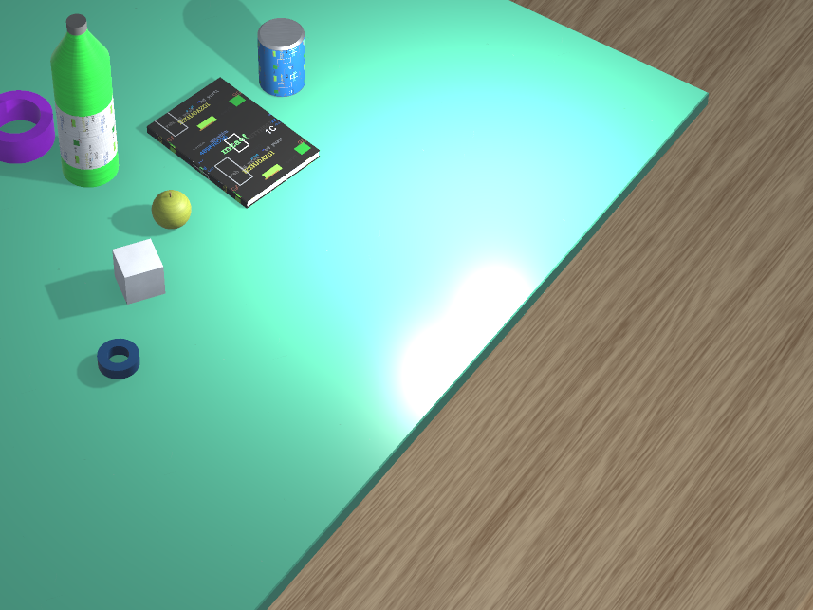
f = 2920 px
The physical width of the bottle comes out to 9 cm.
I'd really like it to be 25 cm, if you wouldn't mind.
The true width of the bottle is 9 cm.
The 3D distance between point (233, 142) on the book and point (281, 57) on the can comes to 15 cm.
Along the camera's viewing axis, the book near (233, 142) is 454 cm out.
